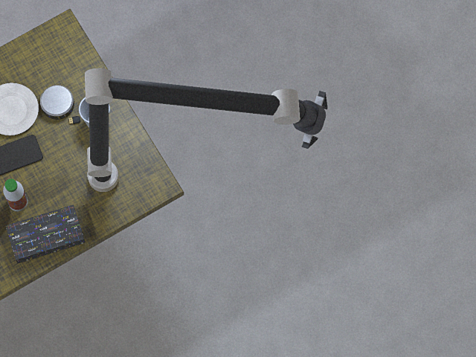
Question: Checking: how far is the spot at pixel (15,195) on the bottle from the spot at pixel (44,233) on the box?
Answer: ~0.13 meters

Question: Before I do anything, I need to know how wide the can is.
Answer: ~0.08 meters

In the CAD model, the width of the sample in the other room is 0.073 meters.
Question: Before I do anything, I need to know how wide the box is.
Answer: ~0.1 meters

